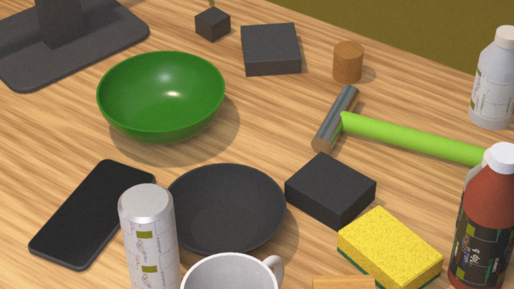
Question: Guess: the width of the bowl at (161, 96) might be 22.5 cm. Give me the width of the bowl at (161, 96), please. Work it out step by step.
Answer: Distance from the camera ≈ 110.1 cm
Endpoints: (96, 97), (223, 97)
Apparent size = 223 - 96 = 127 px
Focal length ≈ 880 px
Physical size = distance from the camera × apparent size / focal length = 110.1 × 127 / 880 = 15.9 cm
